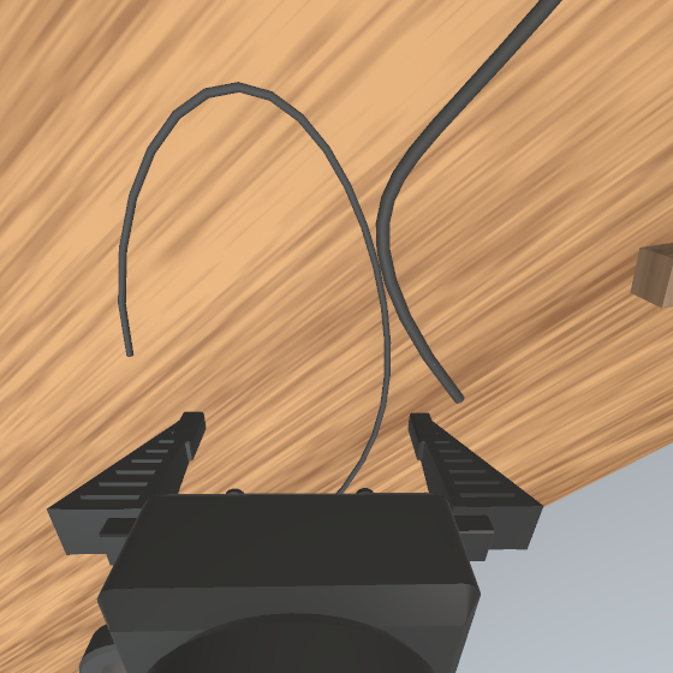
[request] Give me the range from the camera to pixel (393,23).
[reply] I'd say 0.137 m.
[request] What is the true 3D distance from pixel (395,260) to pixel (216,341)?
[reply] I'd say 0.096 m.
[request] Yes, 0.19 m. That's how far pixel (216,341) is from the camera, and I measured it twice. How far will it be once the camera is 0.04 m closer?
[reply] That comes to 0.15 m.
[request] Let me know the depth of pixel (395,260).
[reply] 0.174 m.
